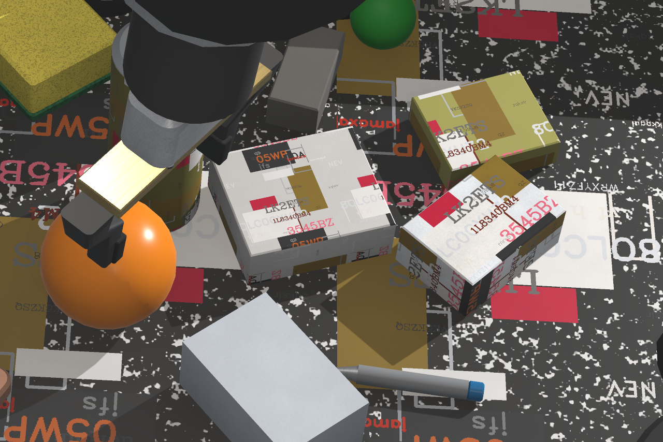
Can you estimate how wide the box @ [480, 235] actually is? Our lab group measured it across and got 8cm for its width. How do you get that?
Actual span ≈ 8.0 cm (your figure)
No estimate is needed, so the answer is 8.0 cm.
